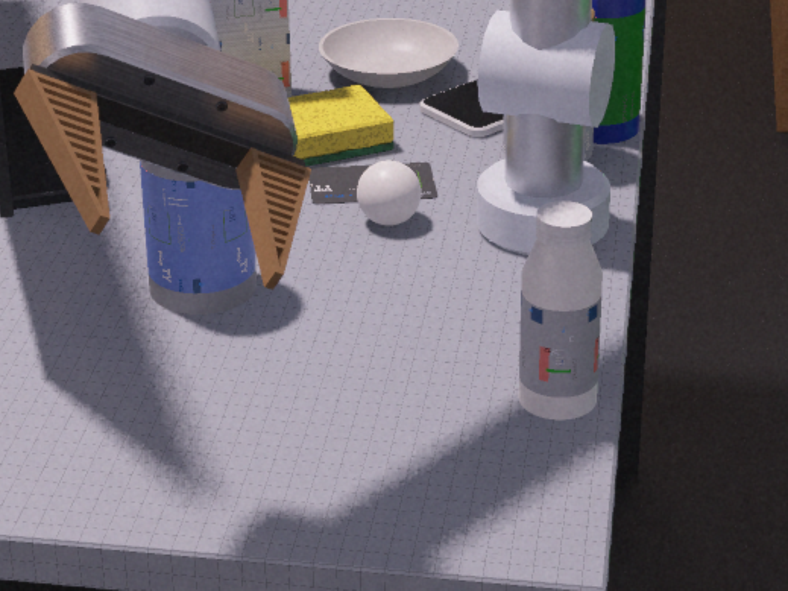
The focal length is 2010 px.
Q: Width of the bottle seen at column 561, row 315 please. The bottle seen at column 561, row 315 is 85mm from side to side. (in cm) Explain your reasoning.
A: True size ≈ 8.5 cm (your figure)
Answer: 8.5 cm
